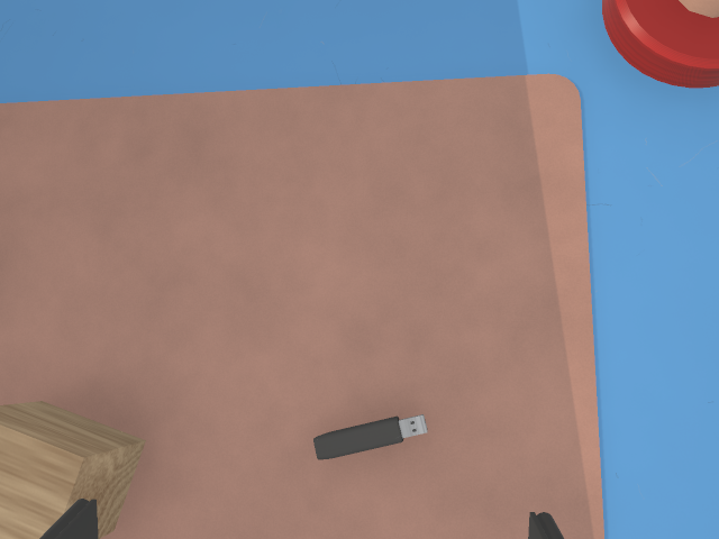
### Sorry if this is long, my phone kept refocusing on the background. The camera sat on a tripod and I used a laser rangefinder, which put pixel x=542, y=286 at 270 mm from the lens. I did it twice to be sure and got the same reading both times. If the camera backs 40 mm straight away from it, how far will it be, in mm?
310 mm

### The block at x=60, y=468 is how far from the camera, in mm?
234 mm

